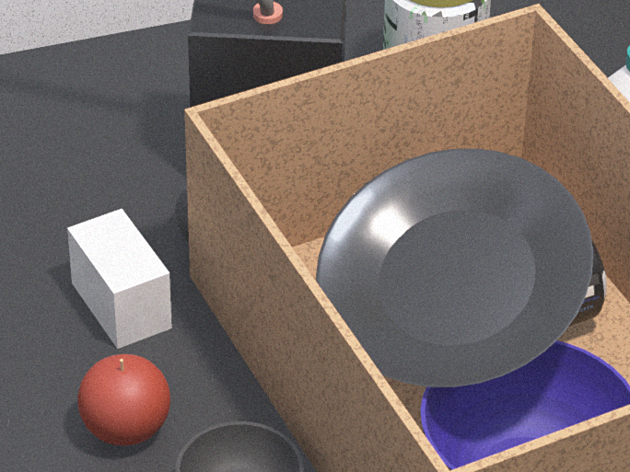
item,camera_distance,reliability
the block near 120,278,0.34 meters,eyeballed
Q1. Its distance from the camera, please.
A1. 1.74 meters.

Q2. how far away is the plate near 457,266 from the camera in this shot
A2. 1.7 meters.

